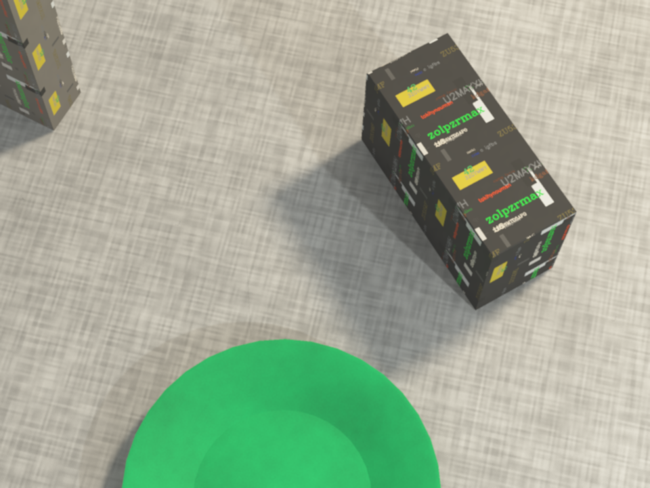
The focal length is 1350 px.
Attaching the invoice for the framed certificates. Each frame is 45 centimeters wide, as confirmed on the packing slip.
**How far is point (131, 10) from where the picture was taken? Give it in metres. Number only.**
1.037

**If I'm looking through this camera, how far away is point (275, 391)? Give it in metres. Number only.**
0.908

